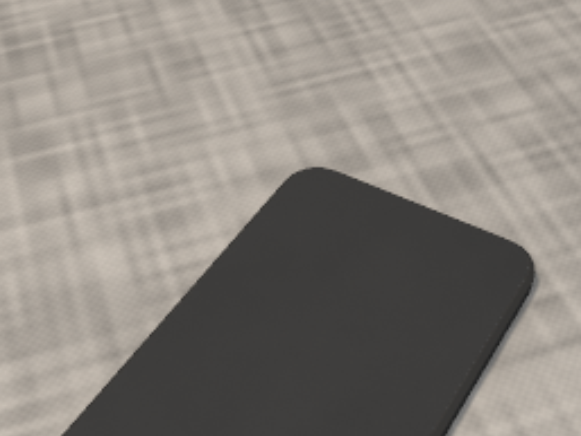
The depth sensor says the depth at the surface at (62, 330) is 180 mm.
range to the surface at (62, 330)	180 mm
